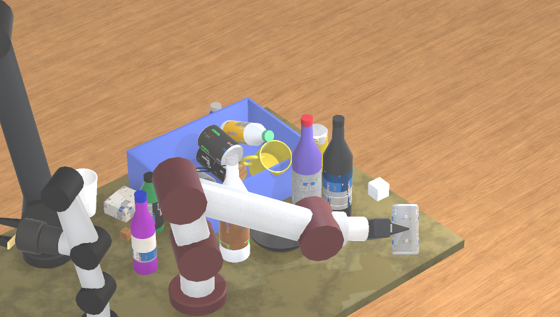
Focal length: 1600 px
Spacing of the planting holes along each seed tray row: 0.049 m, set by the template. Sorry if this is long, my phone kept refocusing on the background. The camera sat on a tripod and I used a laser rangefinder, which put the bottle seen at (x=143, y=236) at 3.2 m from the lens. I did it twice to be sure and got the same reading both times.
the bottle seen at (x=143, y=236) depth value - 3.2 m
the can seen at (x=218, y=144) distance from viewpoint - 3.4 m
